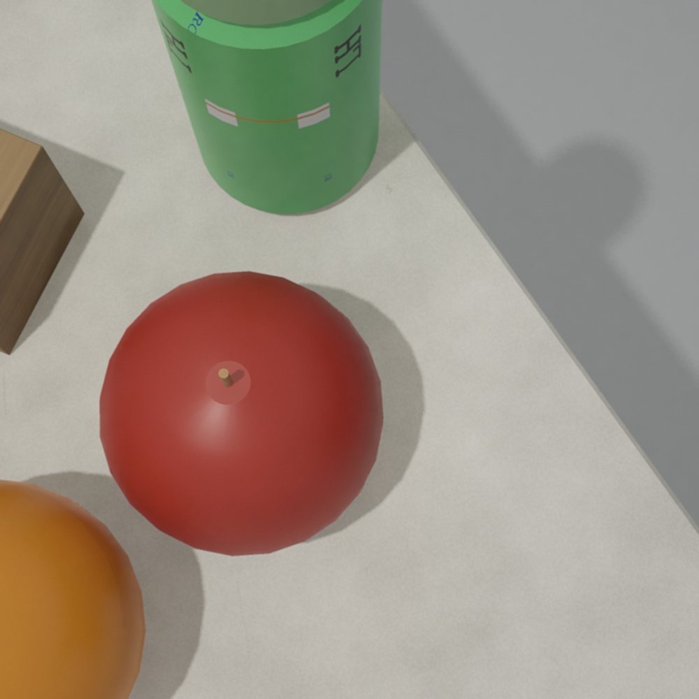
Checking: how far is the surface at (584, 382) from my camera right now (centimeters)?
The camera depth at the surface at (584, 382) is 38cm.
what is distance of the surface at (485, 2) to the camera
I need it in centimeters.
Seen from the camera, the surface at (485, 2) lies at a depth of 111.8cm.
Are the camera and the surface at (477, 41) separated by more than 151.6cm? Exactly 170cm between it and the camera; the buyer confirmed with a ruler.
yes
